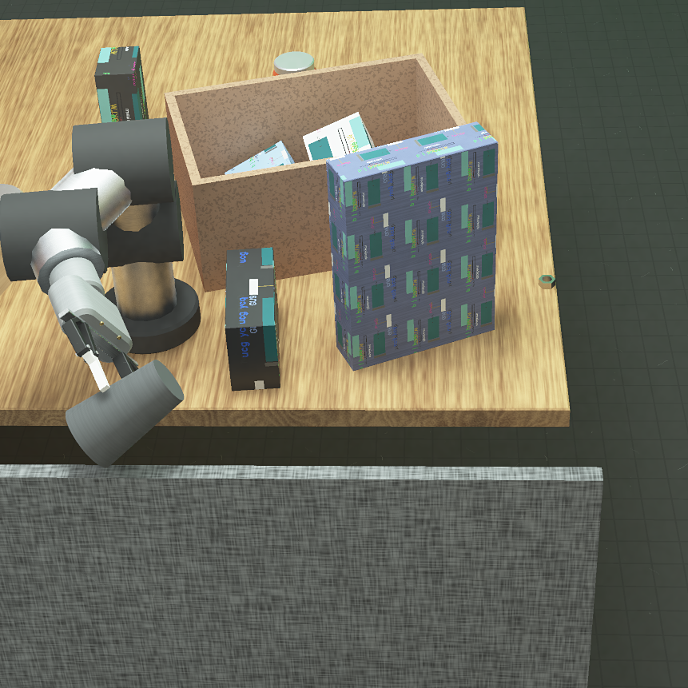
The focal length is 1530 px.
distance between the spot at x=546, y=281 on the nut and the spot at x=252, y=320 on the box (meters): 0.43
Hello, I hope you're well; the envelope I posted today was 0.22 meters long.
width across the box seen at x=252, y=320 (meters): 0.06
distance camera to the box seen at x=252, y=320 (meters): 1.84
